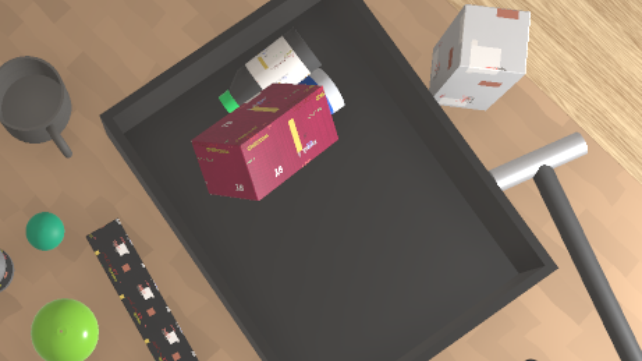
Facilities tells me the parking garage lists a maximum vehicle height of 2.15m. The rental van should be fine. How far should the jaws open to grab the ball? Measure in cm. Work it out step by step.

Distance from the camera: about 149.2 cm
Edge pixels: (25, 231), (63, 231)
Size in pixels = 63 - 25 = 38 px
Focal length: about 1370 px
True size = distance from the camera * size in pixels / focal length = 149.2 * 38 / 1370 = 4.1 cm
